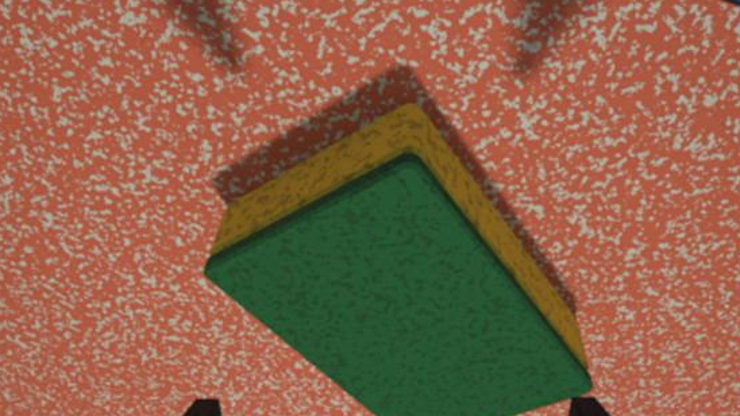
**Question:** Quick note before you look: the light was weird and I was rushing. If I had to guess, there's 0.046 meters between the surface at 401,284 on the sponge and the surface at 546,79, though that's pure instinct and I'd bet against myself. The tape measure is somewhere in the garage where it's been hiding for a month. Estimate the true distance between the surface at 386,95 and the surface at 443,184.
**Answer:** 0.029 meters

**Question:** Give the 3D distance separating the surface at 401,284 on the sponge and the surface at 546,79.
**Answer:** 0.065 meters

